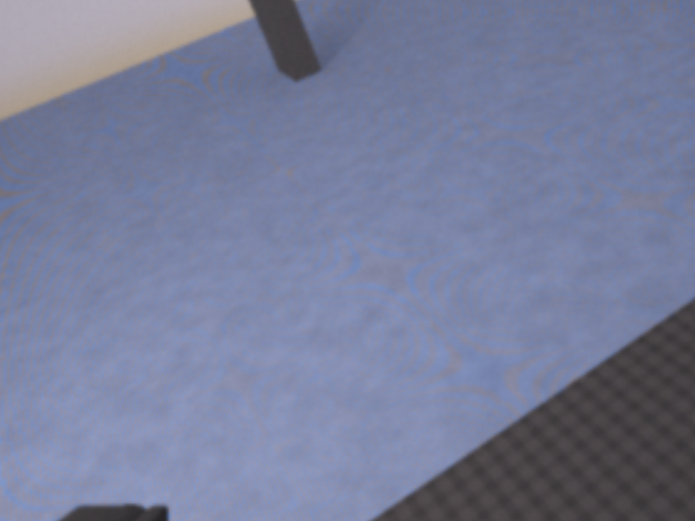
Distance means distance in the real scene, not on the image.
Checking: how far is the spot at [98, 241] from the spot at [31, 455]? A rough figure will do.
3 feet
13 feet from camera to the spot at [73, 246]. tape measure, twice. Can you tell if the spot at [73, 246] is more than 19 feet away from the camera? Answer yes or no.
no
